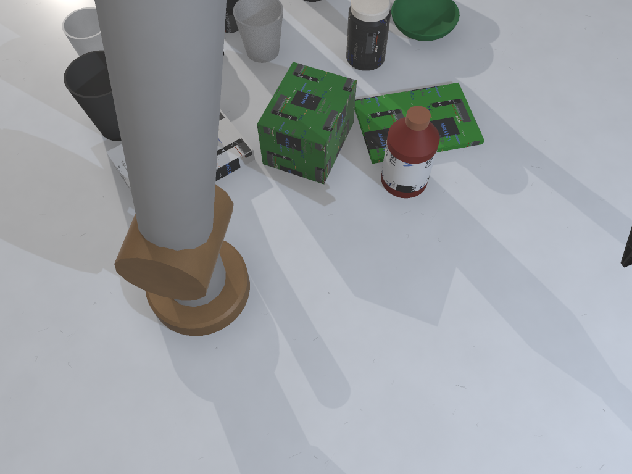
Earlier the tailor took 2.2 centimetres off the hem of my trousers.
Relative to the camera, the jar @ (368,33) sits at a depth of 87 centimetres.
